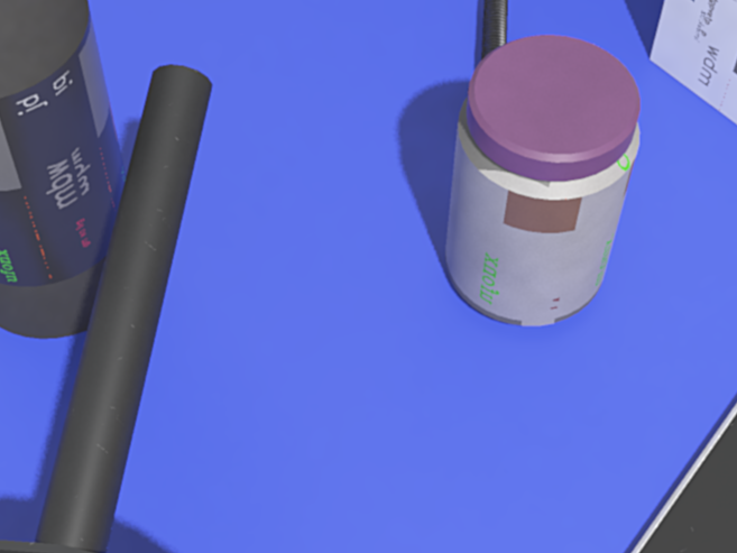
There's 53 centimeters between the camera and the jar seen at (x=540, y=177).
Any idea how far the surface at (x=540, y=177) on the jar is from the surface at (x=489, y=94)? 3.9 centimeters
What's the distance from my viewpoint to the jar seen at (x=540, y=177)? 53 centimeters
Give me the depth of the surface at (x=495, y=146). 52.9 centimeters
